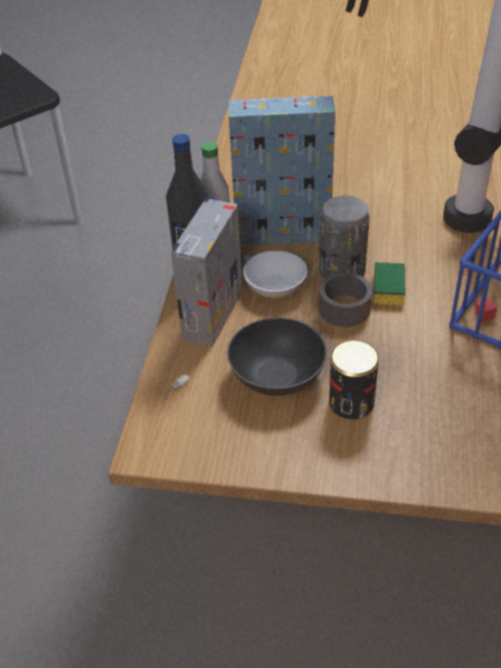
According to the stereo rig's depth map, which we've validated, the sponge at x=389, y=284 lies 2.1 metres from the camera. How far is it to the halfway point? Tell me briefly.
That comes to 1.05 metres.
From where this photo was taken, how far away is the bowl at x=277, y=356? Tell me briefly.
1.98 metres from the camera.
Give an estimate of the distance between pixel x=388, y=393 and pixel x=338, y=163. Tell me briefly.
0.95 metres
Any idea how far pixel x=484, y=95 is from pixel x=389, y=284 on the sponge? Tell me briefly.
It comes to 0.51 metres.
